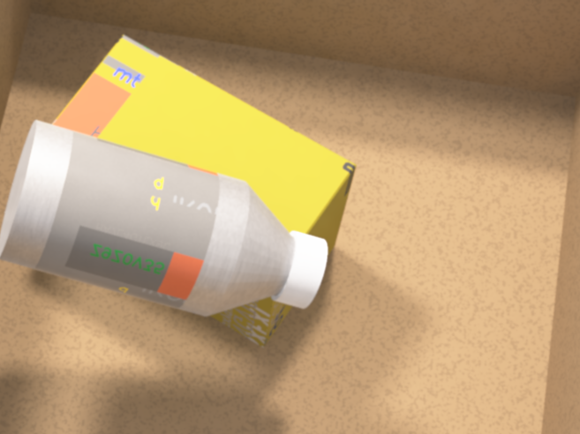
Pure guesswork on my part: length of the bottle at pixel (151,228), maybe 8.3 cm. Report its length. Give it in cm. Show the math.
Distance ≈ 60.8 cm
Edges: (12, 188), (322, 276)
Apparent span = √((322 − 12)² + (276 − 188)²) = 322 px
Focal length ≈ 1510 px
Actual span = distance × apparent span ÷ focal length = 60.8 × 322 ÷ 1510 = 13.0 cm
